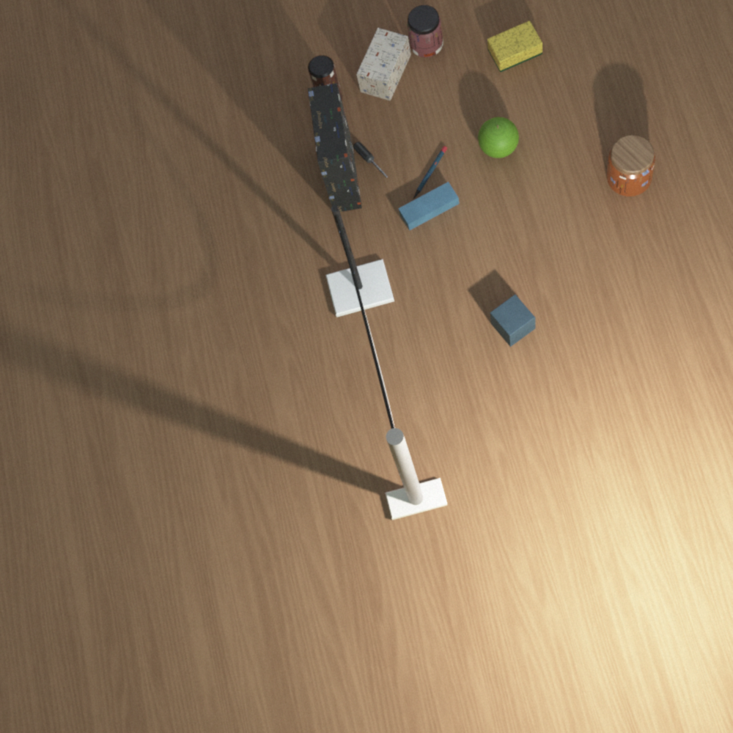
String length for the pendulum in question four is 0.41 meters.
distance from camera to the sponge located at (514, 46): 2.77 meters.
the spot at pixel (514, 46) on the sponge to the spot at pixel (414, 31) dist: 0.21 meters.
